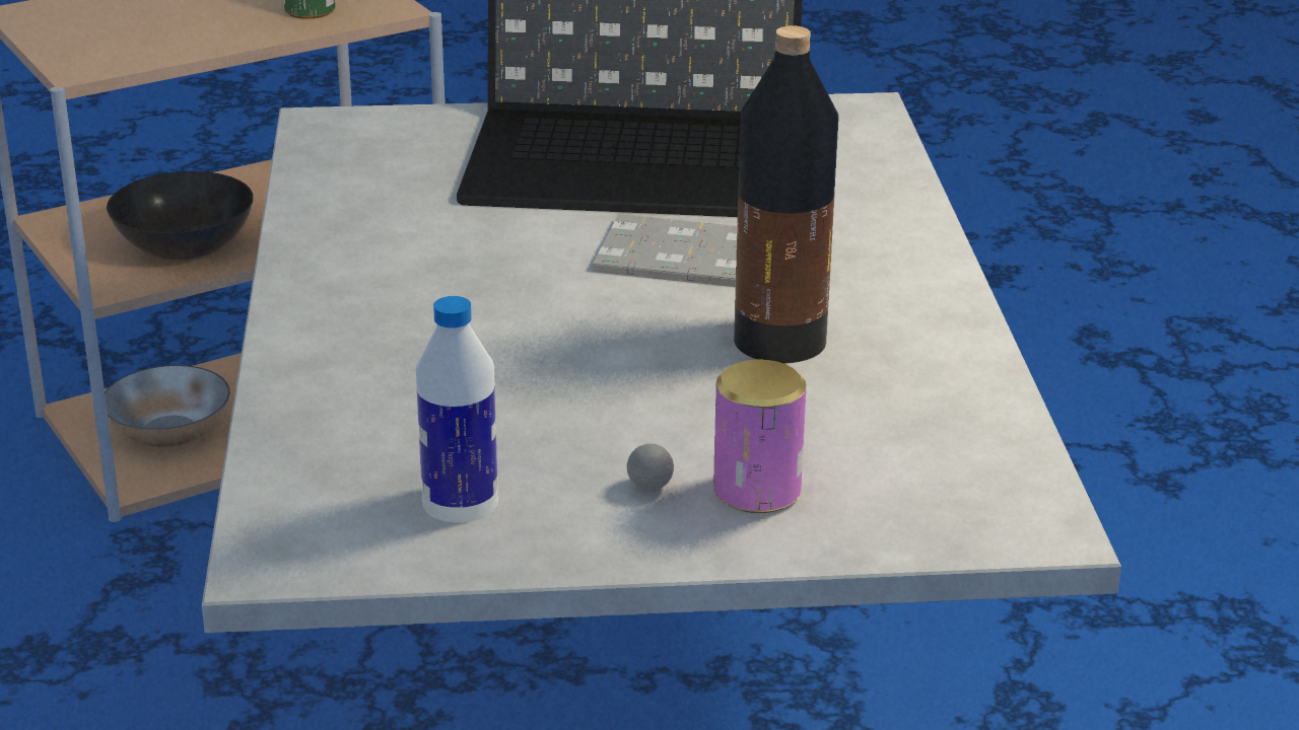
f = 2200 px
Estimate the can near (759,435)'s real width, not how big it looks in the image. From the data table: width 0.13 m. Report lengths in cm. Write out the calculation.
True span ~ 13.0 cm (as stated)
No estimate is needed, so the answer is 13.0 cm.
